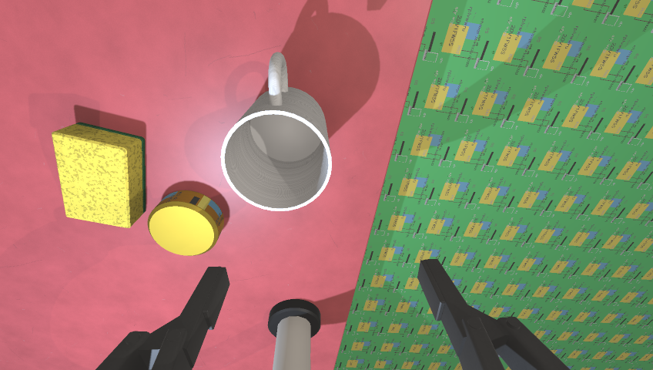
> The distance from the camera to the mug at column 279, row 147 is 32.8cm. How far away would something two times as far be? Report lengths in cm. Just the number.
65.6
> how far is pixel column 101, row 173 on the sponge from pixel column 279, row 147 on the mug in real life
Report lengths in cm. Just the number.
19.2
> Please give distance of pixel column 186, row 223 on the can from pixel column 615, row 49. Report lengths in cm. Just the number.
169.3
